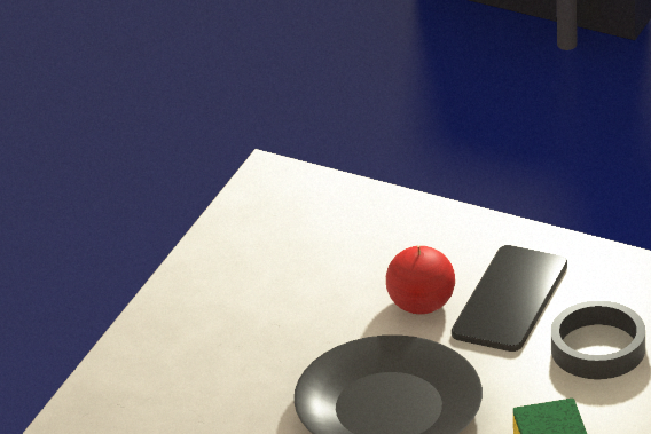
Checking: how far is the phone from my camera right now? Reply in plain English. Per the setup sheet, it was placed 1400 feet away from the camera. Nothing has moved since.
Roughly 13.8 feet. The 1400 feet figure must have the wrong number or unit.

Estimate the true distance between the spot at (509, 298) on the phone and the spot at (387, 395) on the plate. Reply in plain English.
Estimated: 0.6 feet.

